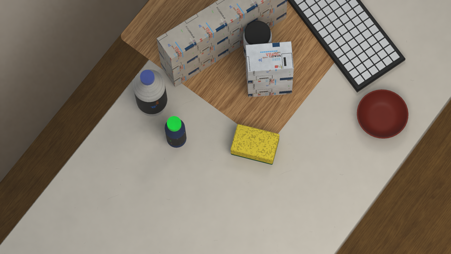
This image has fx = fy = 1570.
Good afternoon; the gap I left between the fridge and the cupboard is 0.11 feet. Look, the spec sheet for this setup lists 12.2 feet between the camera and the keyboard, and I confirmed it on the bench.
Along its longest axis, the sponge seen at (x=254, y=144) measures 0.3 feet.
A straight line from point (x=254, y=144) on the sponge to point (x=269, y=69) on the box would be 0.7 feet long.
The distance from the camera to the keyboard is 12.2 feet.
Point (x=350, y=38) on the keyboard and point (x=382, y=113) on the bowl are 0.6 feet apart.
